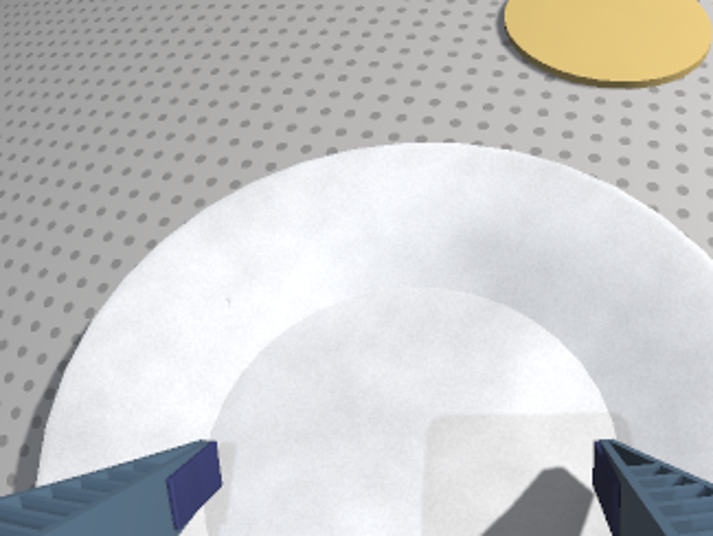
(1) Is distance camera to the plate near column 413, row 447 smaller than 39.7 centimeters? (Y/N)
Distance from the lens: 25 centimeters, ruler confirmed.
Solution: Y.
